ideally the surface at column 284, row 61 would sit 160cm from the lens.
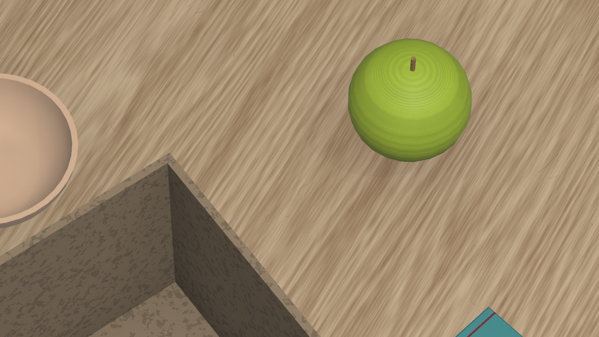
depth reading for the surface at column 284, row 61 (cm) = 135
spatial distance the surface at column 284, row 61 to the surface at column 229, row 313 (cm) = 18
